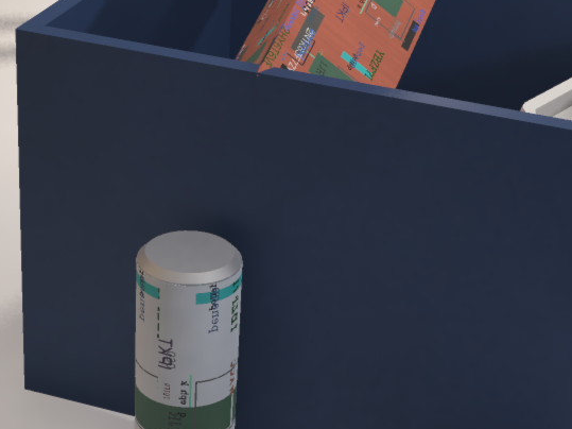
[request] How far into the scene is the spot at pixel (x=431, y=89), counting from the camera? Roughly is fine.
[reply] That's 109 cm.
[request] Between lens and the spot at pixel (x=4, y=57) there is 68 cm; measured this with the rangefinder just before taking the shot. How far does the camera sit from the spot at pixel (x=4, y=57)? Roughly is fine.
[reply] That's given as 68 cm.
